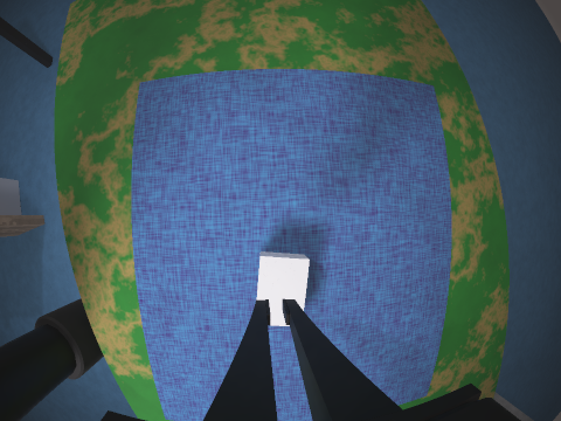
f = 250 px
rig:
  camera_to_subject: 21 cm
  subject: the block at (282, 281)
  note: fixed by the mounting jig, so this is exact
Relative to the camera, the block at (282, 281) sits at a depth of 21 cm.
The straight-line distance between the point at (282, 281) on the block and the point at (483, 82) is 190 cm.
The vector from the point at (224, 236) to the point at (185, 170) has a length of 8 cm.
